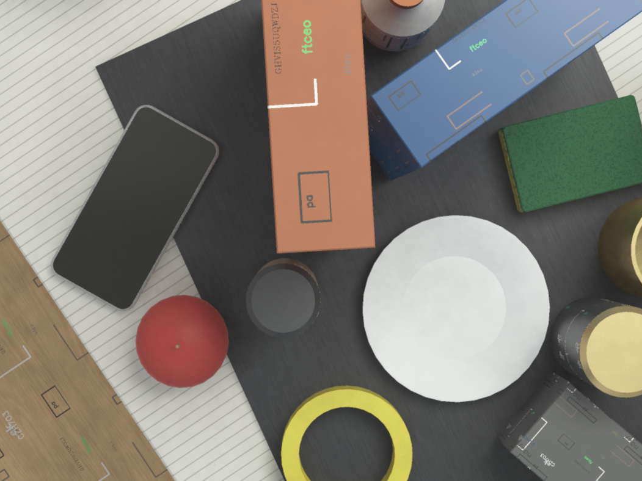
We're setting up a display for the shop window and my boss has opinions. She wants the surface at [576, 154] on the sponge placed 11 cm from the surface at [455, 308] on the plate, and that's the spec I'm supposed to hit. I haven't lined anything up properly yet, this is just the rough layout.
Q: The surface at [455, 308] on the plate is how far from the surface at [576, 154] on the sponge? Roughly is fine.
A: 15 cm
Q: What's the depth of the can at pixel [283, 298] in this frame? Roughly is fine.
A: 95 cm
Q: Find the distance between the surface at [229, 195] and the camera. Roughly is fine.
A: 109 cm
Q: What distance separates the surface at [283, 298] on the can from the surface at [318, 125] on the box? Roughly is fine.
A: 22 cm
